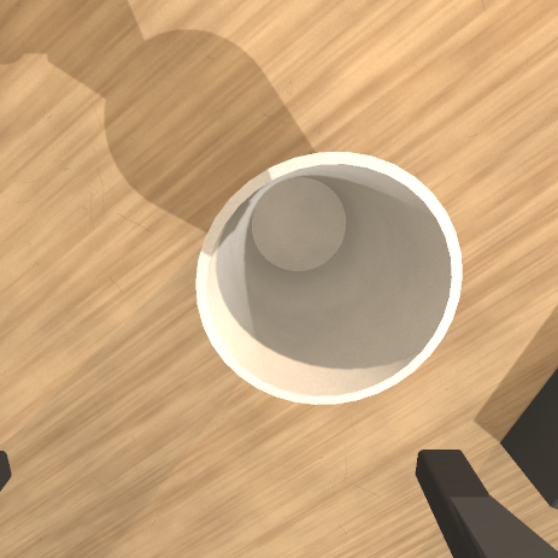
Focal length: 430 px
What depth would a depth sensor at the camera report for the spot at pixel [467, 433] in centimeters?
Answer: 25.9cm.
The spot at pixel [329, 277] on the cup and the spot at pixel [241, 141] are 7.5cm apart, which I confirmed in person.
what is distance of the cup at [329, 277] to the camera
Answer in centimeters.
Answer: 20.1cm.
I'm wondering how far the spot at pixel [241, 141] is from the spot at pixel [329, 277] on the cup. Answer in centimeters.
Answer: 7.5cm.
